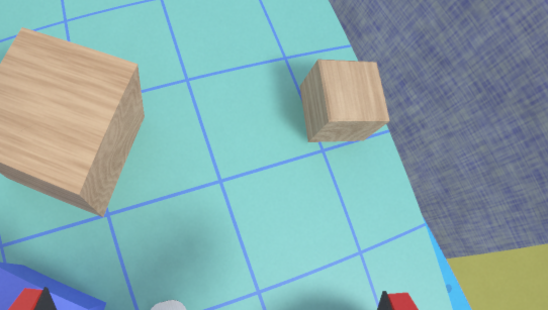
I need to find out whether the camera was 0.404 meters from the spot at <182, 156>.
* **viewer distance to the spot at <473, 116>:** 0.589 meters.
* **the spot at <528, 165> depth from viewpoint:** 0.53 meters.
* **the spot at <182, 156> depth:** 0.207 meters.
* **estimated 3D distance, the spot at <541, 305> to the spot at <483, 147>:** 0.895 meters.
